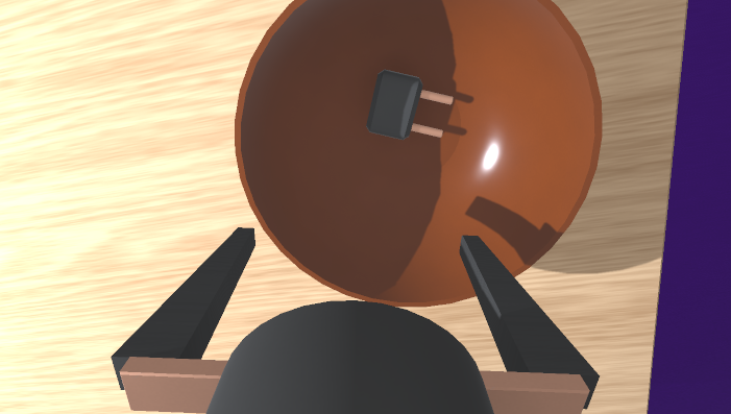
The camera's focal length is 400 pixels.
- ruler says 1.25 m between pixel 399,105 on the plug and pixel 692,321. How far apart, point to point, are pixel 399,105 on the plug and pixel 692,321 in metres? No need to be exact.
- 1.25 m
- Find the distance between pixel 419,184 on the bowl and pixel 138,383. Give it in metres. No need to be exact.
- approximately 0.19 m
